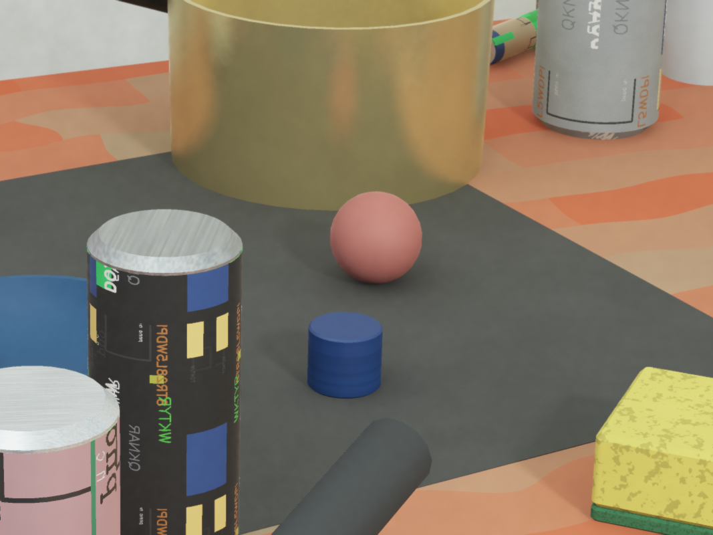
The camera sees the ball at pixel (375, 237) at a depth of 114.6 cm.
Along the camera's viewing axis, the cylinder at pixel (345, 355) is 104.6 cm out.
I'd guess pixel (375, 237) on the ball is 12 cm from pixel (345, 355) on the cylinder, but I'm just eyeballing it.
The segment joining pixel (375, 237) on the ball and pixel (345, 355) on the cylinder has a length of 11.3 cm.
